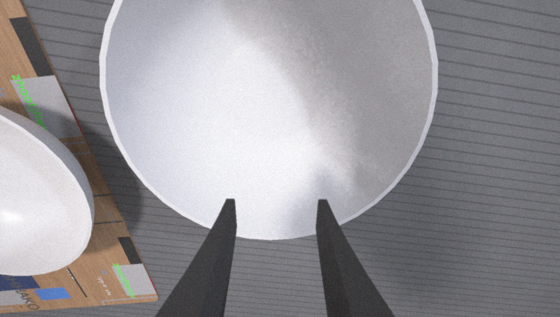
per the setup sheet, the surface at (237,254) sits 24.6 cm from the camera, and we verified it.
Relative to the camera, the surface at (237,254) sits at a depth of 24.6 cm.
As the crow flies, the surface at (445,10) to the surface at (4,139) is 28.7 cm.
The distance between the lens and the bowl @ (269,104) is 18 cm.
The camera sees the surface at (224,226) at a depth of 5.6 cm.
